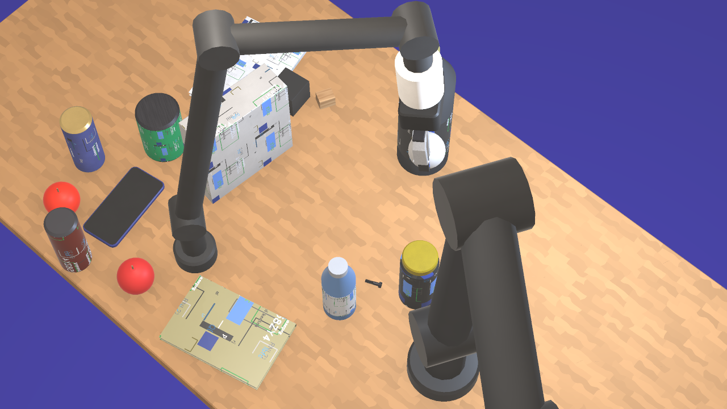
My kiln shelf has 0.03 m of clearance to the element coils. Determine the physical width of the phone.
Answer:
0.07 m
